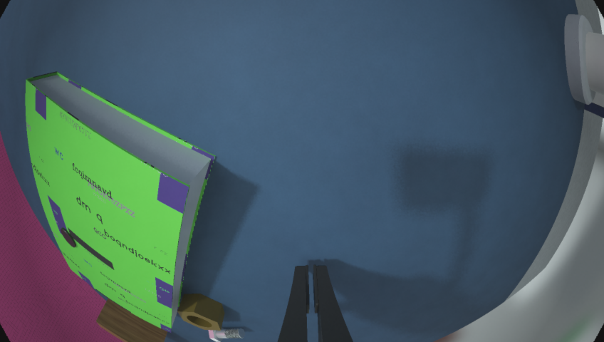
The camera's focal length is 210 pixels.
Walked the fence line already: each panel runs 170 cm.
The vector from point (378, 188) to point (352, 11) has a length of 8 cm.
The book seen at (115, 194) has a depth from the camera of 7 cm.
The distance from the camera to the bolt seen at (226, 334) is 17 cm.
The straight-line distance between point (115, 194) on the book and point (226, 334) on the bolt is 19 cm.
